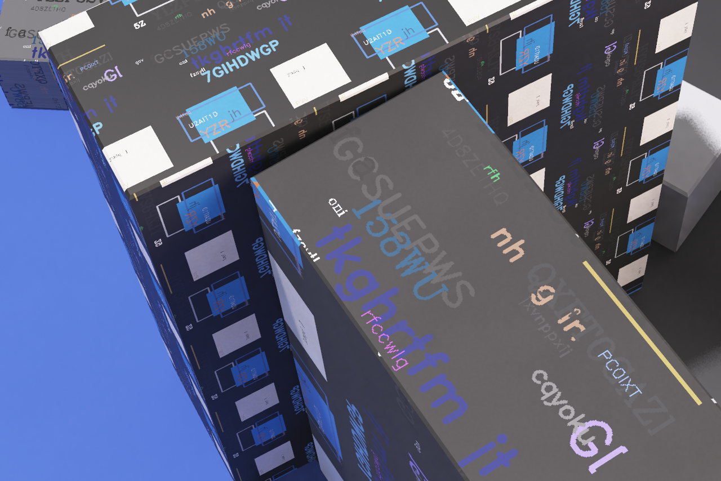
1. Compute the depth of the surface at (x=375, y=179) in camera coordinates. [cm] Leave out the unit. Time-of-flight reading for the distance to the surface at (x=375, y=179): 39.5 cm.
39.5
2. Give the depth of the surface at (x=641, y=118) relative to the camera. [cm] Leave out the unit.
49.1
